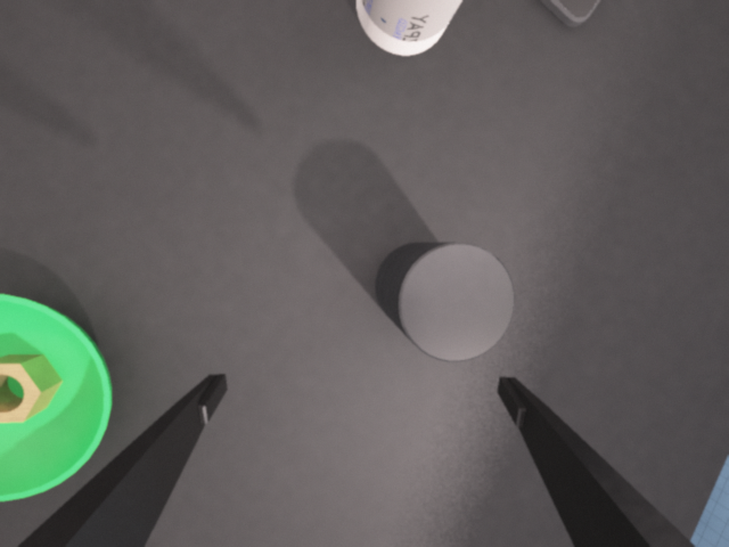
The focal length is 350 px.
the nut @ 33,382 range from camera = 7in
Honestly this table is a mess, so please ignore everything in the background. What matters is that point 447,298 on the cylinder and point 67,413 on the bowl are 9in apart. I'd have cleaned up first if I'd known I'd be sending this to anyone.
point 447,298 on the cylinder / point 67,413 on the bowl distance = 9in
